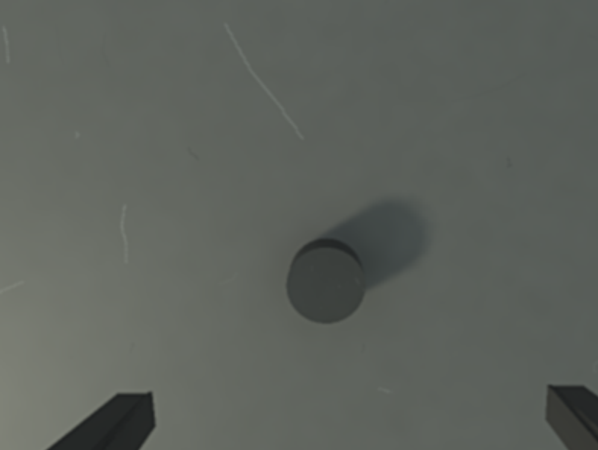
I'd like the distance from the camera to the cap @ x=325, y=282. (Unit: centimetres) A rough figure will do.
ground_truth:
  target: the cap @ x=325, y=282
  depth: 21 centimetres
21 centimetres
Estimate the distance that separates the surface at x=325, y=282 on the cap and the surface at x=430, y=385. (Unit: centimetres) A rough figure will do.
8 centimetres
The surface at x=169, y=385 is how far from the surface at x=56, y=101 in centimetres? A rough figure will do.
14 centimetres
